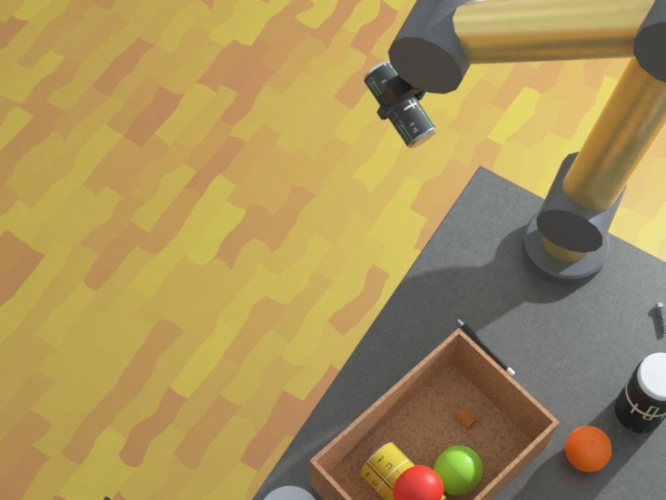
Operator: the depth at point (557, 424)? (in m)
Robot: 1.58 metres
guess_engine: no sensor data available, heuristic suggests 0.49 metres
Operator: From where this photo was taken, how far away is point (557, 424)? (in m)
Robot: 1.58 metres
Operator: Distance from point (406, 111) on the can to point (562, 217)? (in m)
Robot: 0.29 metres
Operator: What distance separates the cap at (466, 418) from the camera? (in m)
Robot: 1.69 metres
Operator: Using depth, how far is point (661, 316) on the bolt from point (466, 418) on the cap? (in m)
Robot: 0.37 metres
